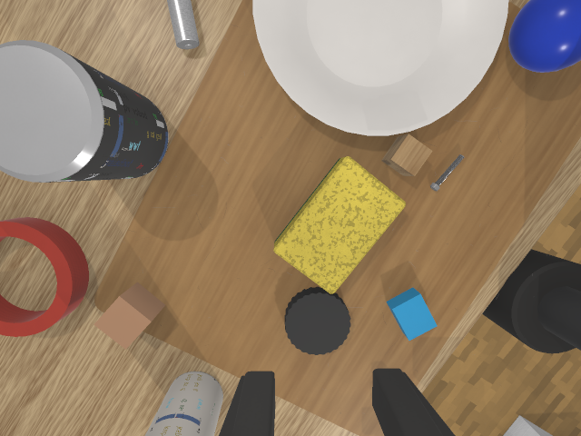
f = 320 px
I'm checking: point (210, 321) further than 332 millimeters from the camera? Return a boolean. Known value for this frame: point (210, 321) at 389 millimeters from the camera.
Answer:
True.
